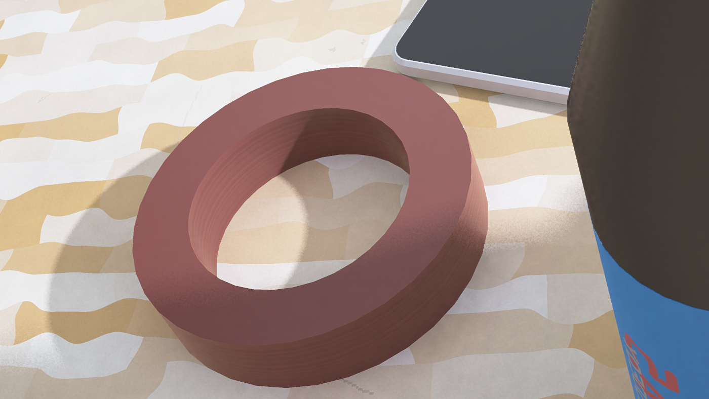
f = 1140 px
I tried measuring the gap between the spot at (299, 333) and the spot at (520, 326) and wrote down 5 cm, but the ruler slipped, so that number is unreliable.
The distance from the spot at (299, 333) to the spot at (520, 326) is 7 cm.
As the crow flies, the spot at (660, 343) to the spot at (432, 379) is 13 cm.
